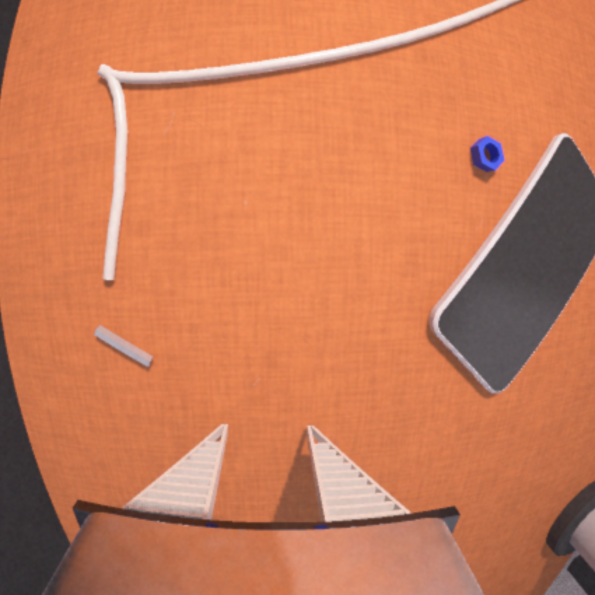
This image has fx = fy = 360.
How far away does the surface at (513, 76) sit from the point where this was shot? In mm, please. ~158 mm
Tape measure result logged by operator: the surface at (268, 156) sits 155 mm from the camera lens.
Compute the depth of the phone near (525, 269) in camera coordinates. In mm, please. ~171 mm
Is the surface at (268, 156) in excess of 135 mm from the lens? yes
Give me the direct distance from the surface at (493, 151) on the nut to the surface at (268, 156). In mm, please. ~120 mm
